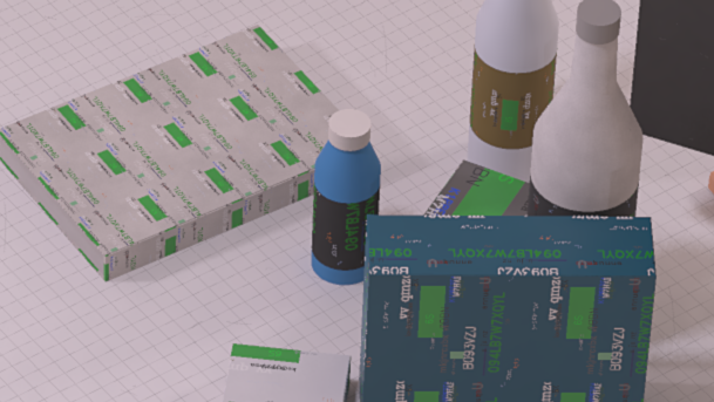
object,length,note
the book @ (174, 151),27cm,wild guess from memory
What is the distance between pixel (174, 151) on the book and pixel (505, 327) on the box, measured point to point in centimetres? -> around 36cm
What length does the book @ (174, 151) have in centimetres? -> around 23cm
